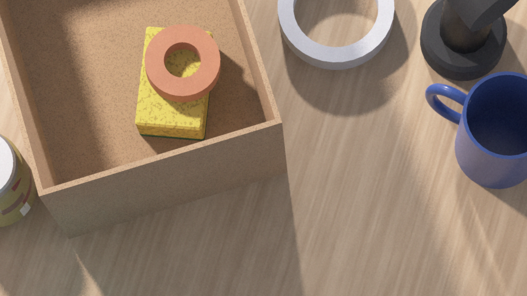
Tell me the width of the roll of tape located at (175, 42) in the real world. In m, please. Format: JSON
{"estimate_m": 0.06}
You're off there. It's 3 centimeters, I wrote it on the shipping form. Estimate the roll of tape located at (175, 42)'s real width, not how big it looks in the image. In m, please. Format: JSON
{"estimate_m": 0.03}
